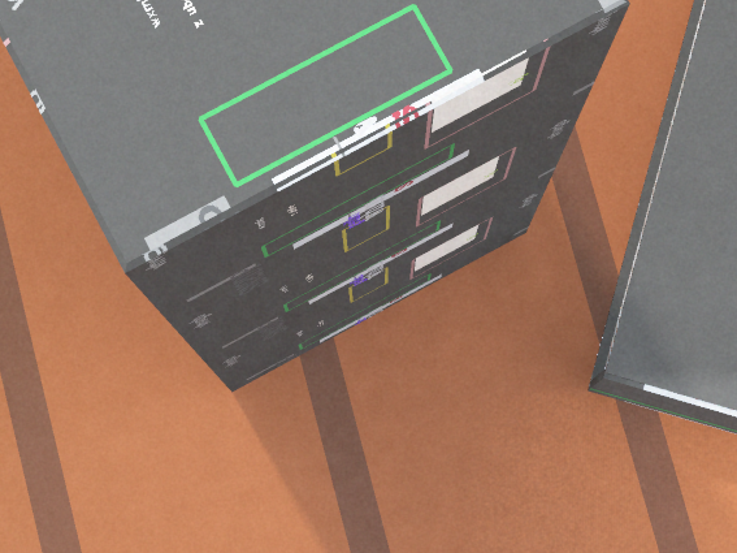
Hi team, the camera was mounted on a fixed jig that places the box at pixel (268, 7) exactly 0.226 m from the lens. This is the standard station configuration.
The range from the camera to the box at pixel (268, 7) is 0.226 m.
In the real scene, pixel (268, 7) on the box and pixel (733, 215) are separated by 0.158 m, point to point.
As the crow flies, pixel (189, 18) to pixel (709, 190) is 0.16 m.
